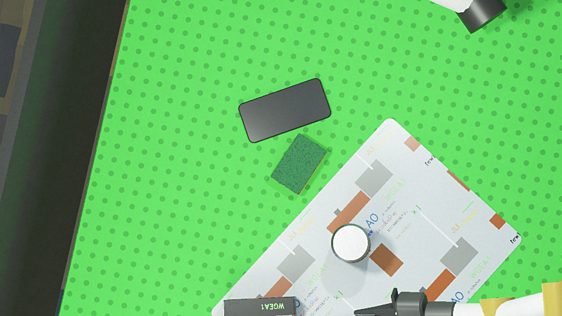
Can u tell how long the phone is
0.5 feet.
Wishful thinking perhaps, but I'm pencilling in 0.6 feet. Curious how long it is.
0.5 feet end to end.
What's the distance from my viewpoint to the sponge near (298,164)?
Roughly 14.1 feet.
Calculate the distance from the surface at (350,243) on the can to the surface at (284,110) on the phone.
About 0.9 feet apart.
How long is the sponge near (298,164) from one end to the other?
Roughly 0.3 feet at its longest.
